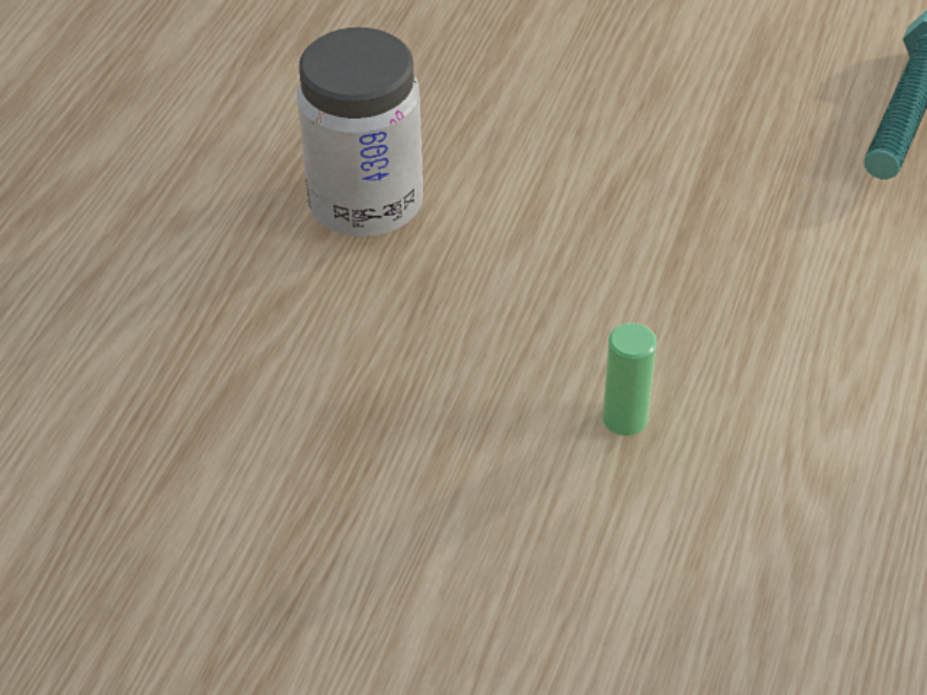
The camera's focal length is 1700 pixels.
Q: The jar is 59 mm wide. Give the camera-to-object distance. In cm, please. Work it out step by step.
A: Real size = 5.9 cm, as given
Edges: (301, 134), (420, 129)
Size in pixels = sqrt((420 - 301)^2 + (134 - 129)^2) = 119 px
Depth = focal length * real size / size in pixels = 1700 * 5.9 / 119 = 84.3 cm
